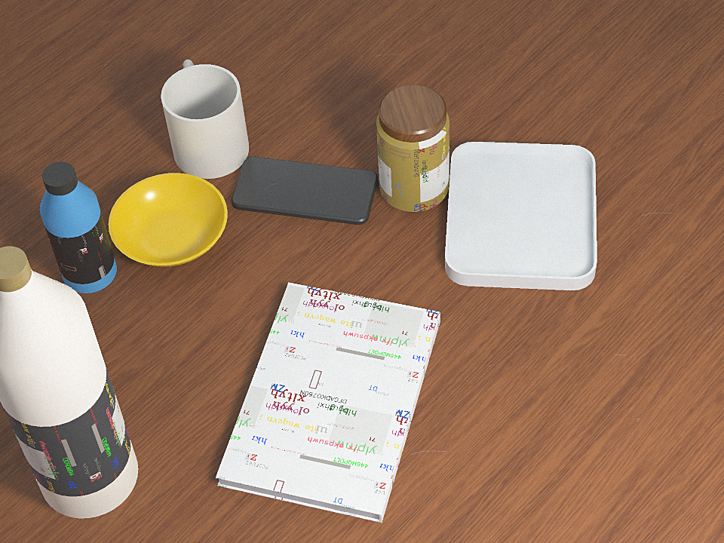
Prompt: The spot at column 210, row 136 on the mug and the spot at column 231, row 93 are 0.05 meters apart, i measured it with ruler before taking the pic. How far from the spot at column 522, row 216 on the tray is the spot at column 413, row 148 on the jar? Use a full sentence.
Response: The spot at column 413, row 148 on the jar and the spot at column 522, row 216 on the tray are 0.11 meters apart.

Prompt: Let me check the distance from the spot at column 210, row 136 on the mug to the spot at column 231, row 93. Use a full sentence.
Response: The vector from the spot at column 210, row 136 on the mug to the spot at column 231, row 93 has a length of 0.05 meters.

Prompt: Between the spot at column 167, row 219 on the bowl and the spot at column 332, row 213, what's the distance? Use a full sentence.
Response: The direct distance between the spot at column 167, row 219 on the bowl and the spot at column 332, row 213 works out to 0.13 meters.

